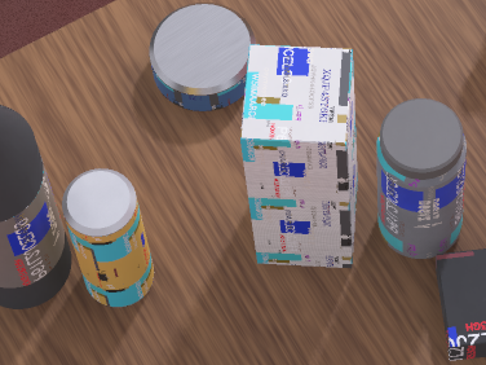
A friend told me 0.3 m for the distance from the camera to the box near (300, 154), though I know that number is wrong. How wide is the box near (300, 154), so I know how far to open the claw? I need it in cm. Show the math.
Distance: about 144.1 cm
Endpoints: (243, 155), (356, 155)
Span in the image = 356 - 243 = 113 px
Focal length: about 2090 px
True span = distance * span in the image / focal length = 144.1 * 113 / 2090 = 7.8 cm
